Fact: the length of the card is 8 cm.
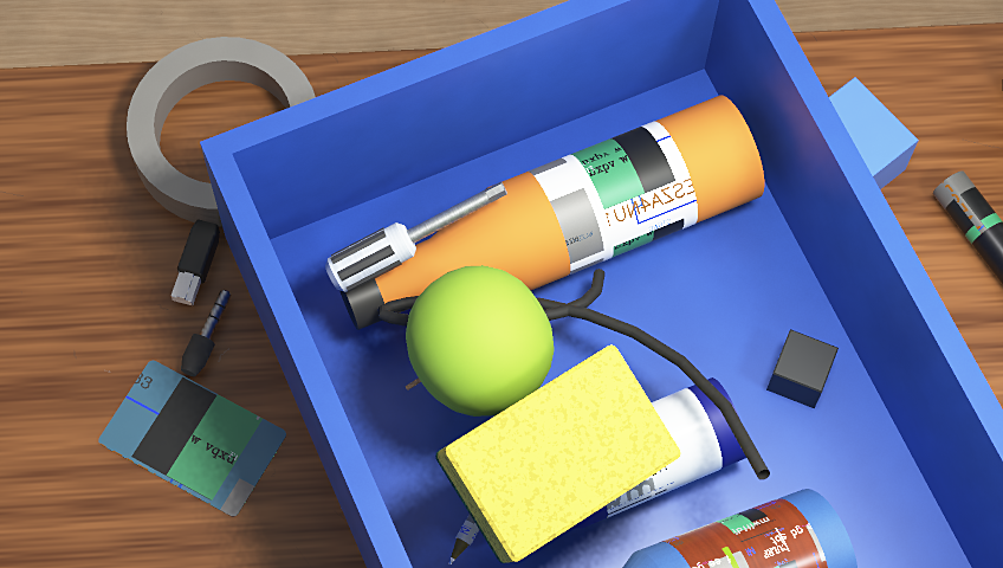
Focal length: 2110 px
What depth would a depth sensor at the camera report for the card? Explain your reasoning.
Physical size ≈ 8.0 cm (from the question)
Opposite edges: (124, 400), (262, 475)
Size in pixels = √((262 - 124)² + (475 - 400)²) = 157 px
Depth = focal length · physical size / size in pixels = 2110 · 8.0 / 157 = 107.5 cm
